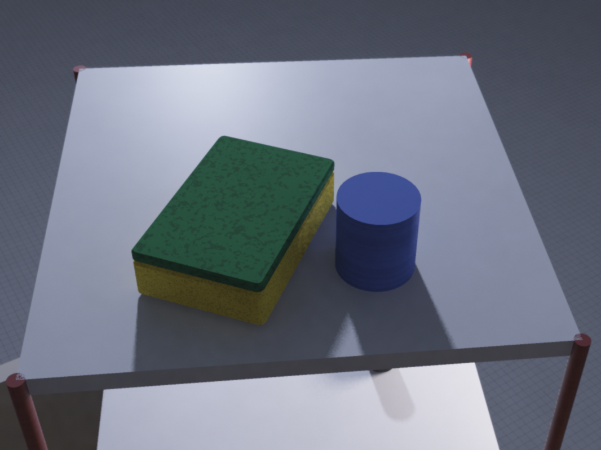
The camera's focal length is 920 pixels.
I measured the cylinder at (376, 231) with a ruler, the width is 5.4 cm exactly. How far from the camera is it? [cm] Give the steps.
True span ≈ 5.4 cm (as stated)
Opposite edges: (335, 229), (418, 234)
Span in the image = √((418 - 335)² + (234 - 229)²) = 83 px
Distance = focal length · true span / span in the image = 920 · 5.4 / 83 = 59.9 cm
